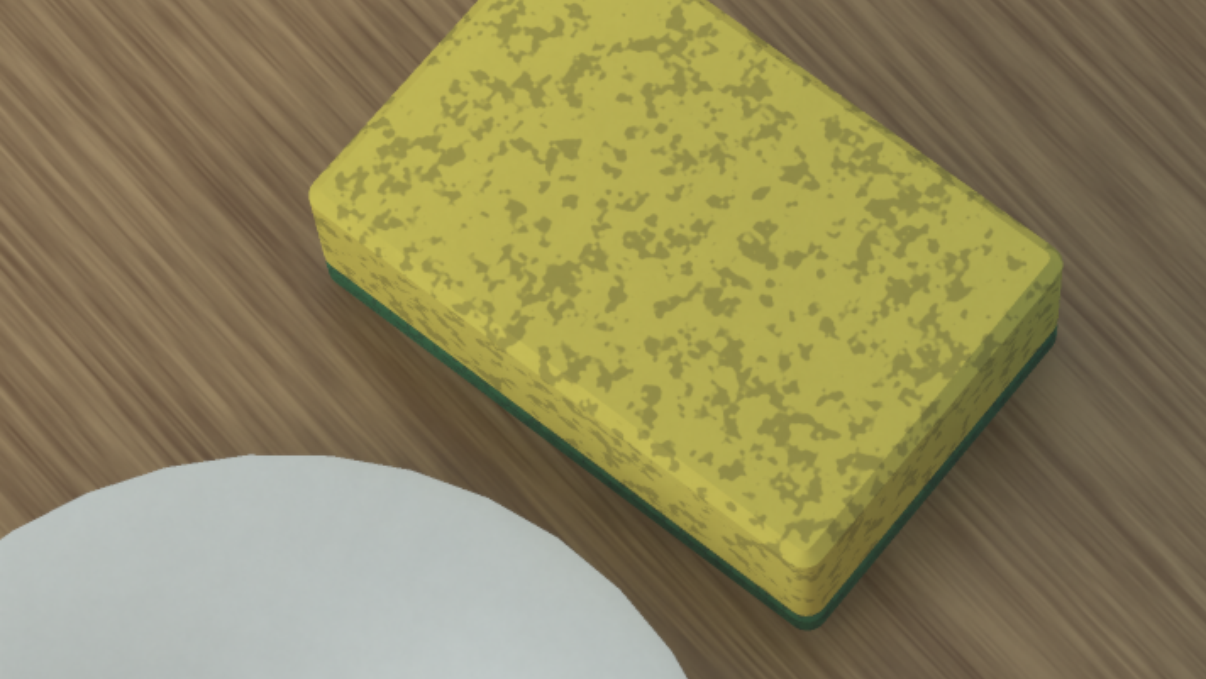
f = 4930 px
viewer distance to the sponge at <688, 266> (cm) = 73.9
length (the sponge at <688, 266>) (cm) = 10.2
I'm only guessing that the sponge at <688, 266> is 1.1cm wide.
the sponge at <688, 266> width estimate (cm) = 6.9
